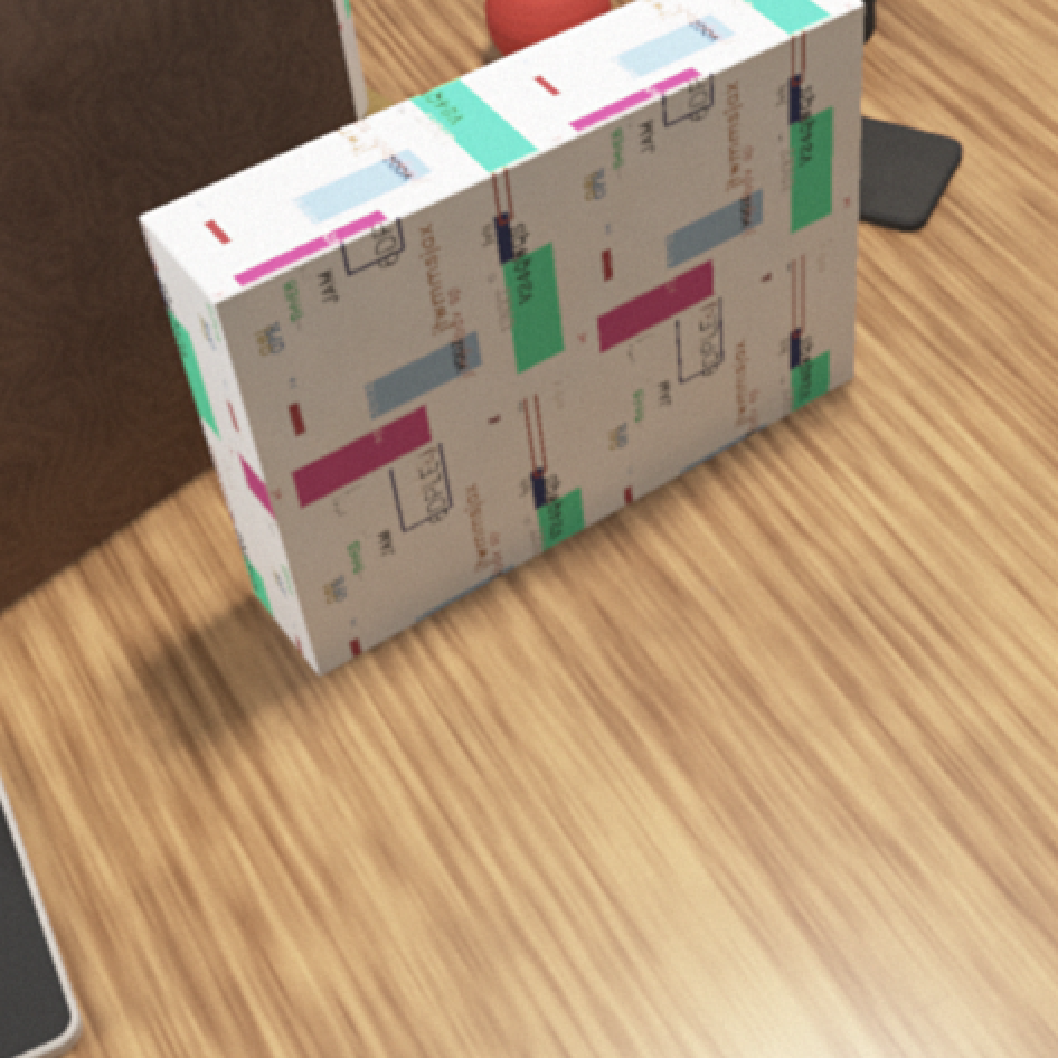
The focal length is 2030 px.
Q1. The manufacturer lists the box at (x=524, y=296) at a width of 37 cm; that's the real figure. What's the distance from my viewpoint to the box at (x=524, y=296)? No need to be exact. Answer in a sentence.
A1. That's 99 cm.

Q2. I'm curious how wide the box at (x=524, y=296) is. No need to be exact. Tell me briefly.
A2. From what you told me, 37 cm.

